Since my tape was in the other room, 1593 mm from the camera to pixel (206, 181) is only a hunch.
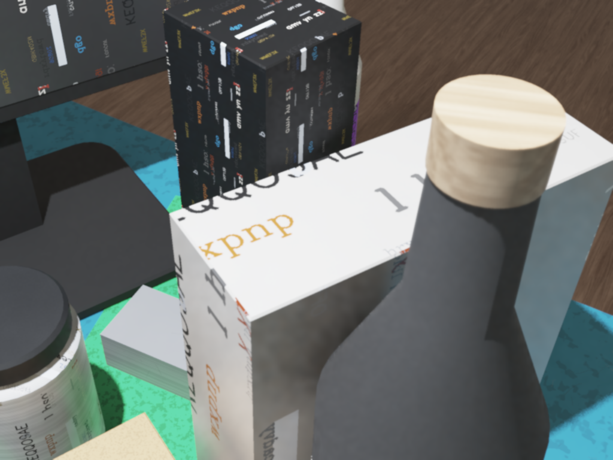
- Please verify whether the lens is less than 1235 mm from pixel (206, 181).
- yes
